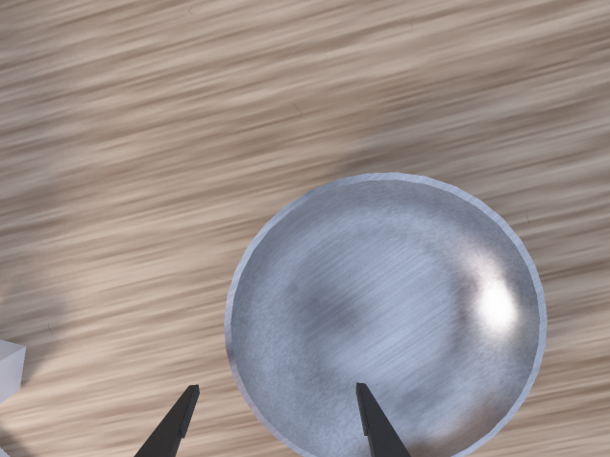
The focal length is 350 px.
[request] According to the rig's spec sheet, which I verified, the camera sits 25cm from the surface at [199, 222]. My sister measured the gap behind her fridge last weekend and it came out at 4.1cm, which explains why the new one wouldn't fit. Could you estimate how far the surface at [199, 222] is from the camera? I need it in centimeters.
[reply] 25cm
